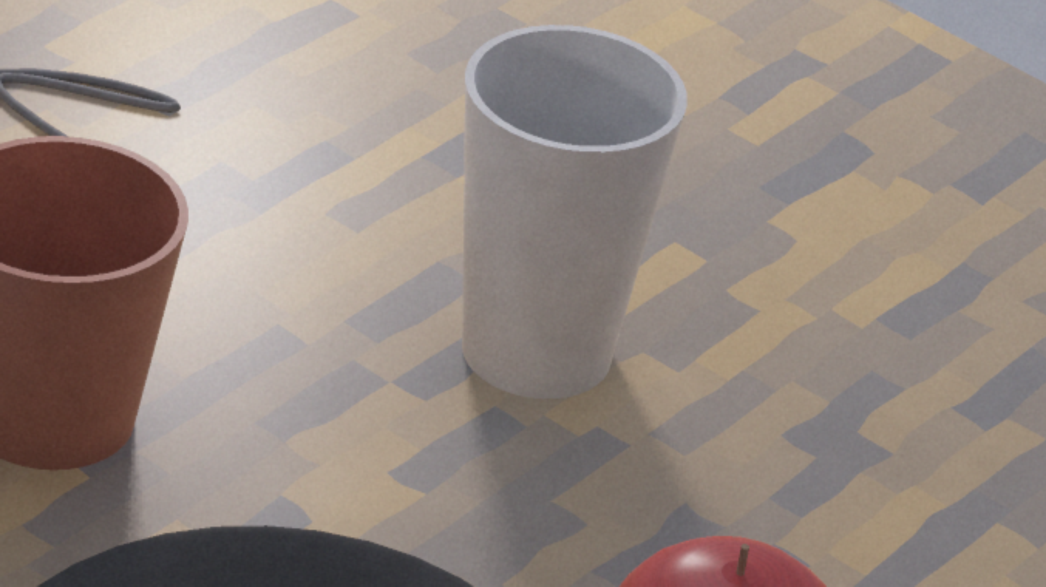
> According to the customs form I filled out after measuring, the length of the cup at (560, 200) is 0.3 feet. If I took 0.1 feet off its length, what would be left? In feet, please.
0.2
